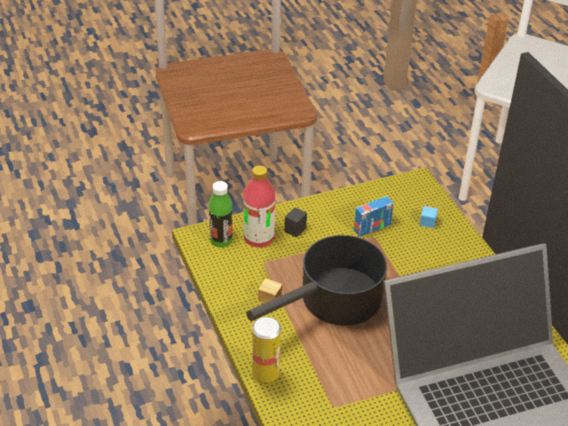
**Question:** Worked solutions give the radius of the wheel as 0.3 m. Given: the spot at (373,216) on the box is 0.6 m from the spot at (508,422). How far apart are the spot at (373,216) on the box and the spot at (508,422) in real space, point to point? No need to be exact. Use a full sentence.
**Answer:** The Euclidean distance from the spot at (373,216) on the box to the spot at (508,422) measures 0.6 m.

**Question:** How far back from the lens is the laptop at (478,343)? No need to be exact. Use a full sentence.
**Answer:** In camera coordinates, the laptop at (478,343) has a depth of 2.1 m.

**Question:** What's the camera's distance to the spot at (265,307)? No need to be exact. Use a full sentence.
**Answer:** The range from the camera to the spot at (265,307) is 2 m.

